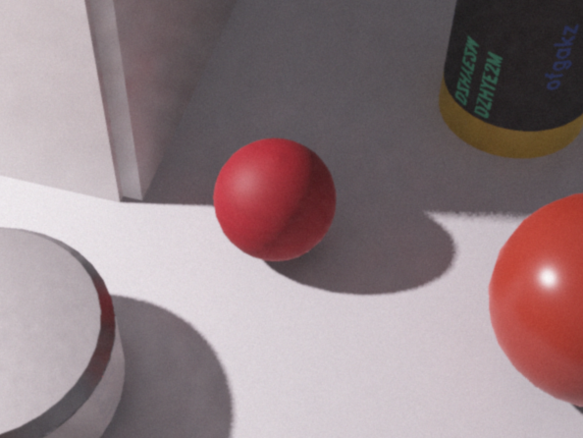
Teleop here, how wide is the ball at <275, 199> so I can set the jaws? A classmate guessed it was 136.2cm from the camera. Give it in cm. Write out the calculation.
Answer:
Distance ≈ 34.1 cm
Endpoints: (214, 199), (336, 199)
Apparent span = 336 − 214 = 122 px
Focal length ≈ 1010 px
True span = distance × apparent span ÷ focal length = 34.1 × 122 ÷ 1010 = 4.1 cm
